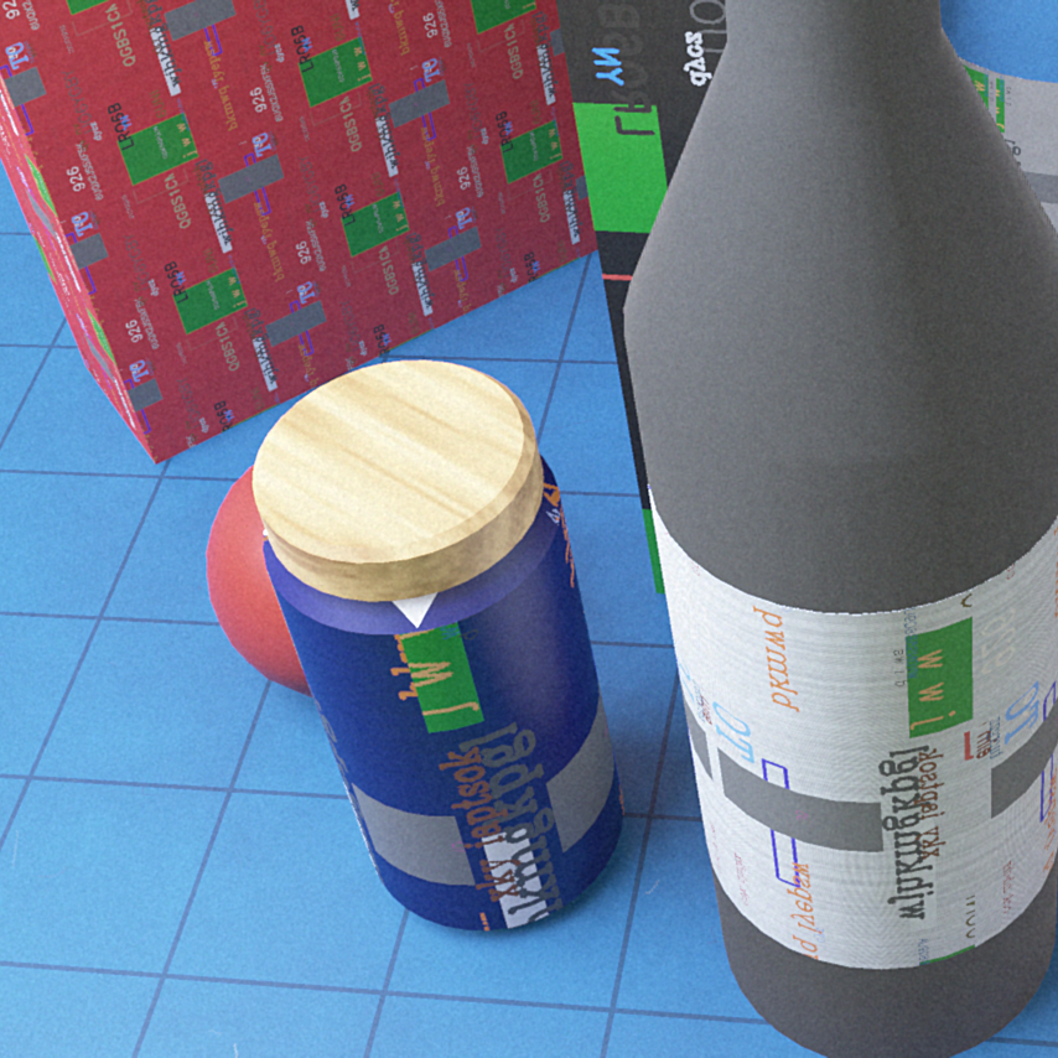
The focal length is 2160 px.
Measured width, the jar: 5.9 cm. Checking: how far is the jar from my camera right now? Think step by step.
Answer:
Real size: about 5.9 cm (your figure)
Edges: (310, 693), (580, 597)
Apparent size = sqrt((580 - 310)^2 + (693 - 597)^2) = 287 px
Distance from the camera = focal length * real size / apparent size = 2160 * 5.9 / 287 = 44.4 cm
